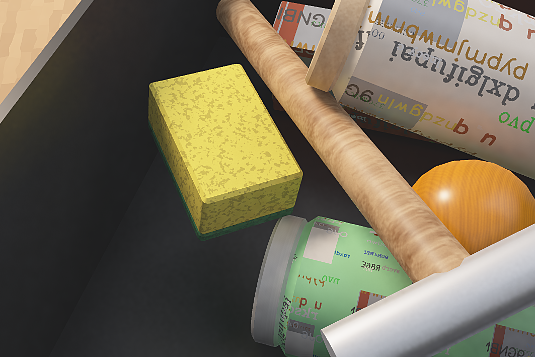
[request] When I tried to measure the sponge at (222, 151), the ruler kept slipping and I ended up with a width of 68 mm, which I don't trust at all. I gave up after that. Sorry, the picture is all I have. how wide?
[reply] 64 mm
